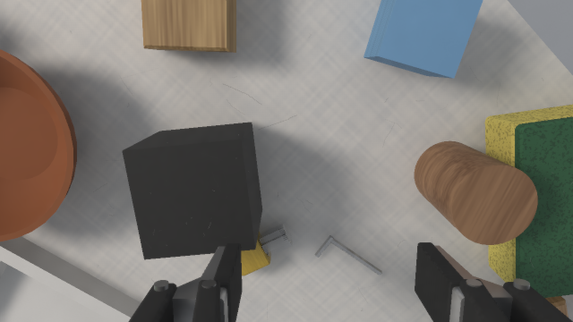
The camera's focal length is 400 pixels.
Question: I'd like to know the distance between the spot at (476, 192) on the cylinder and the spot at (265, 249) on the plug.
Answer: 0.11 meters

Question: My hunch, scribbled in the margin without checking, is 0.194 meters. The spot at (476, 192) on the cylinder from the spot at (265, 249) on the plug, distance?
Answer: 0.11 meters

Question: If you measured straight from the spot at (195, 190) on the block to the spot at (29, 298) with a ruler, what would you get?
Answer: 0.148 meters

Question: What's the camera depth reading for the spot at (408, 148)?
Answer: 0.215 meters

